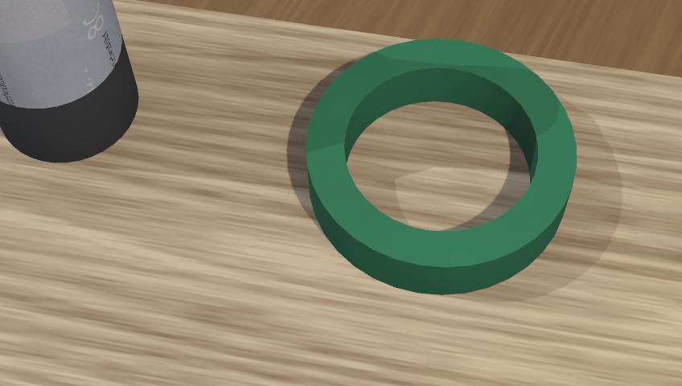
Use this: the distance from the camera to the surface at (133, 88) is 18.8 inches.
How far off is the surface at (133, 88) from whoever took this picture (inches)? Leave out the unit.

18.8

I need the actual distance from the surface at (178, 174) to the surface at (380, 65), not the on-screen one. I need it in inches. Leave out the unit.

3.7

